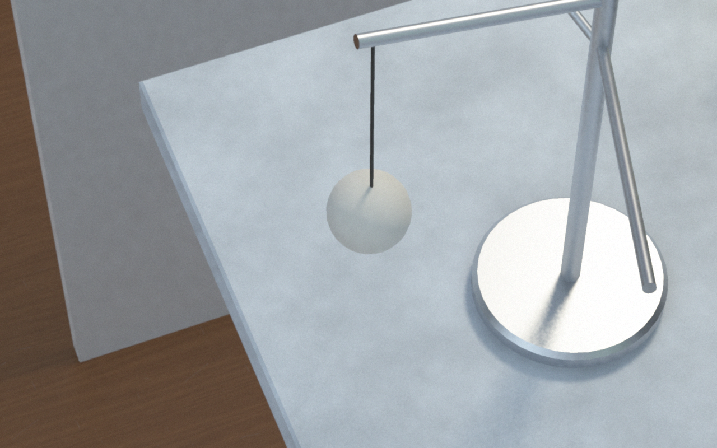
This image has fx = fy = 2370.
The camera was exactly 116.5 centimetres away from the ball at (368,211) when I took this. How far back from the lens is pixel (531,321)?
Approximately 128.8 centimetres
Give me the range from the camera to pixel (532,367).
Approximately 128.8 centimetres
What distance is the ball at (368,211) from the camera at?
116.5 centimetres
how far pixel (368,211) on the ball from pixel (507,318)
Approximately 15.6 centimetres
